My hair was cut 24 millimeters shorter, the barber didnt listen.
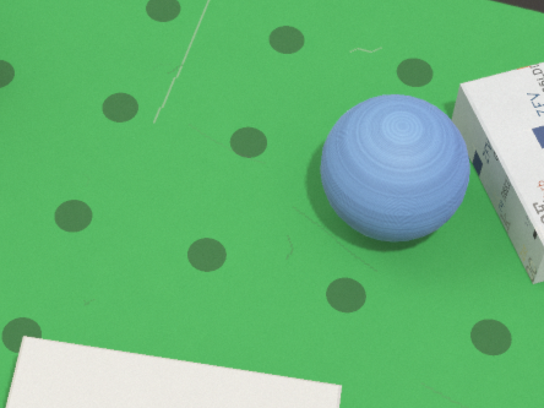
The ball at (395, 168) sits 450 millimeters from the camera.
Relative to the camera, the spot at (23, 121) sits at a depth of 500 millimeters.
